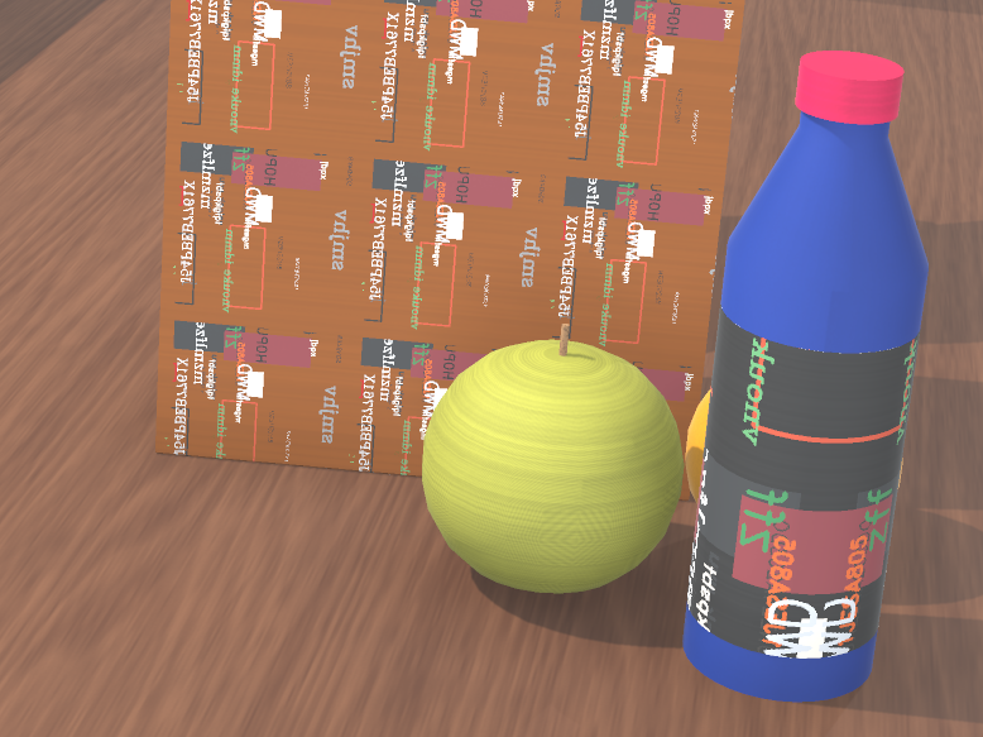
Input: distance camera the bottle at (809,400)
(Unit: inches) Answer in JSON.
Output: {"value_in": 27.7}
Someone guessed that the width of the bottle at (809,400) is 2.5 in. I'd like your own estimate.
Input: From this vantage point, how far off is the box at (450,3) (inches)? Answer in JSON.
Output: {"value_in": 31.6}
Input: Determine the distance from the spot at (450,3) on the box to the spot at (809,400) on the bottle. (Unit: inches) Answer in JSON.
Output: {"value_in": 7.5}
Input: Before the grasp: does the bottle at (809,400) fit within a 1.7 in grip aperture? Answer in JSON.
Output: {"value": false}
